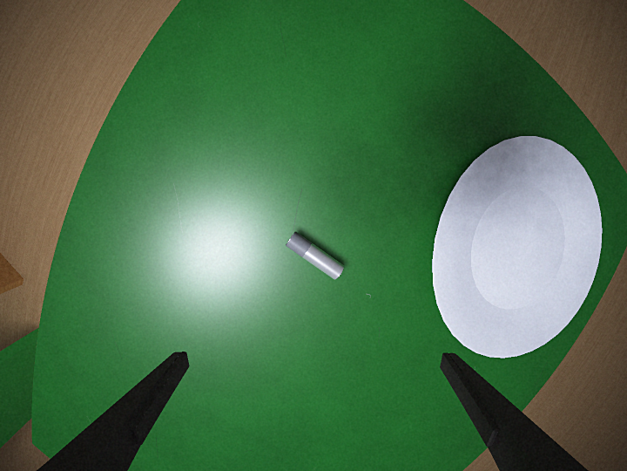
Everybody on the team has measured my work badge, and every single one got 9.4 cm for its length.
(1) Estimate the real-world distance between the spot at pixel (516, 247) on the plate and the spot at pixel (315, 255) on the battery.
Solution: 19.4 cm
